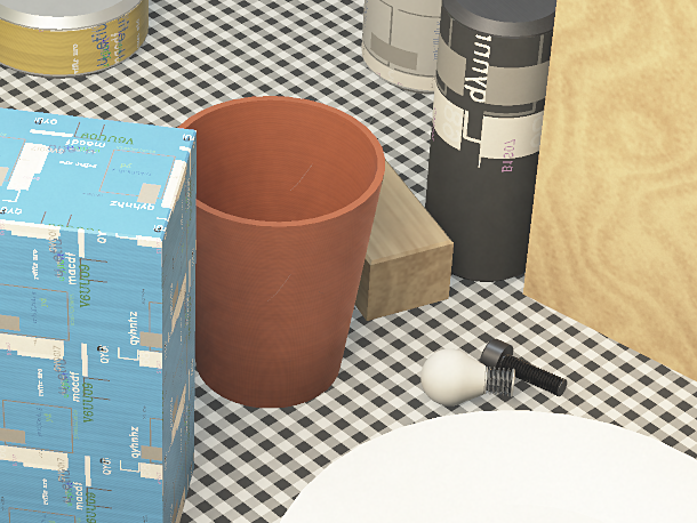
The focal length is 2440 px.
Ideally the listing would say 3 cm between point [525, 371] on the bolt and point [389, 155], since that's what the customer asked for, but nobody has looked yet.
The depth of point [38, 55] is 115 cm.
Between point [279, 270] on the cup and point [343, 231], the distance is 3 cm.
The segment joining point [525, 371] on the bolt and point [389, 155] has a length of 17 cm.
